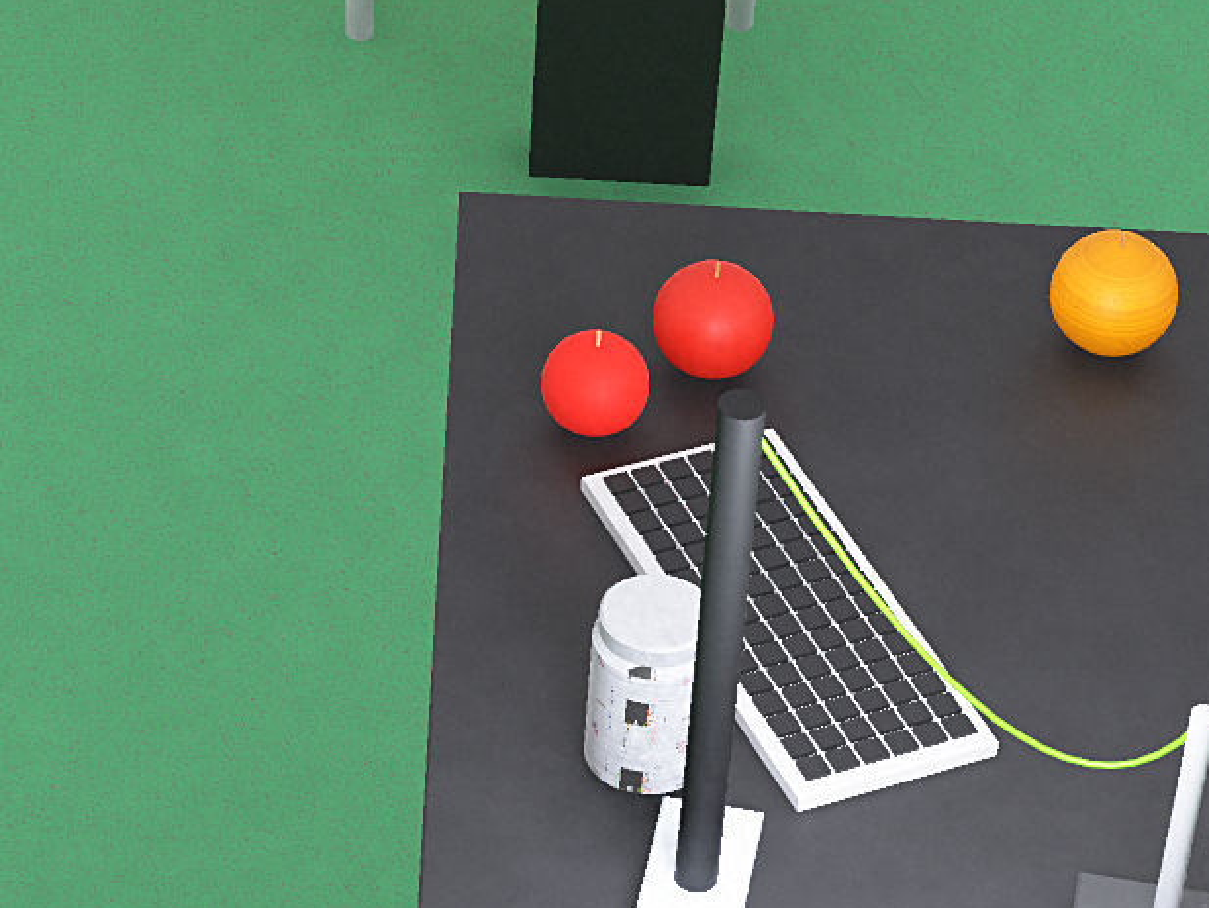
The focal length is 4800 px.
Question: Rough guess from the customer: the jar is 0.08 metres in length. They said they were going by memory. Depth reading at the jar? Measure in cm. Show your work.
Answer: Physical size ~ 12.5 cm
Edges: (630, 790), (649, 575)
Apparent size = sqrt((649 - 630)**2 + (790 - 575)**2) = 216 px
Depth = focal length * physical size / apparent size = 4800 * 12.5 / 216 = 277.8 cm
